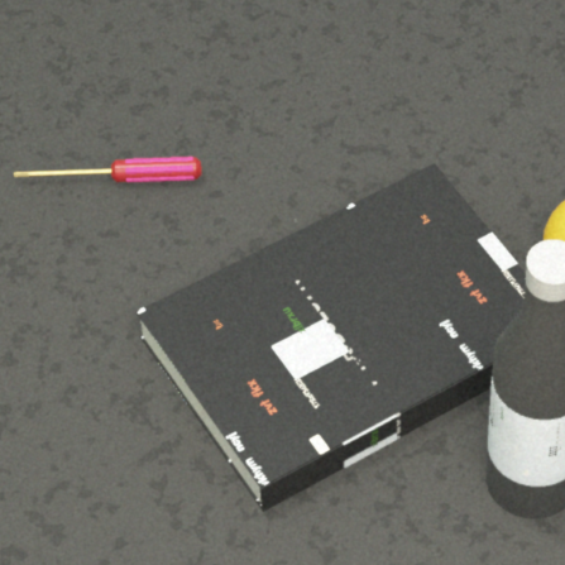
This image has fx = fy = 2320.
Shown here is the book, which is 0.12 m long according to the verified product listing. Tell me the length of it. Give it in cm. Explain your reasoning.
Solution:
True size = 12.0 cm (from the question)
There's nothing to calculate: the length is 12.0 cm.
